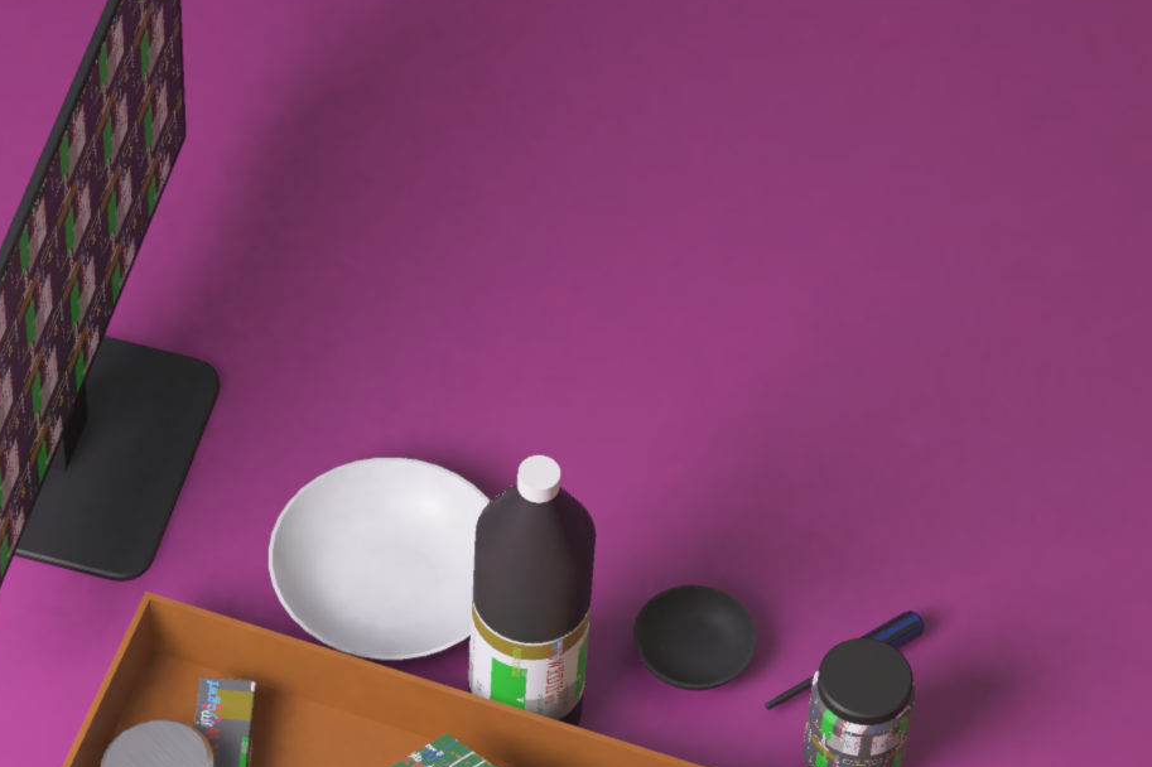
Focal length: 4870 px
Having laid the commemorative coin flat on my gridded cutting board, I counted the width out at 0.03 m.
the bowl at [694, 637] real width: 0.09 m
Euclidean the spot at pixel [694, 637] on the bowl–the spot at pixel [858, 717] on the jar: 0.21 m
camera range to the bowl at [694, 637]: 3.77 m
